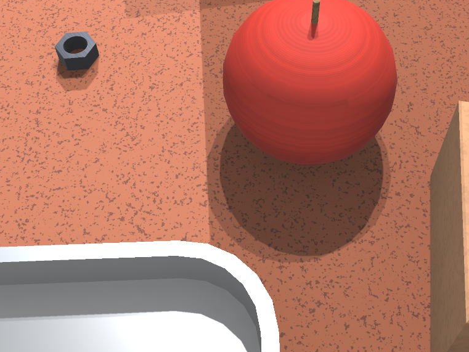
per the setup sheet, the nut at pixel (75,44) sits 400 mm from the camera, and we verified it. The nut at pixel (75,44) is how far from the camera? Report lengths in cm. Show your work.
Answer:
Depth = 40.0 cm (your figure)
So the depth is 40.0 cm.
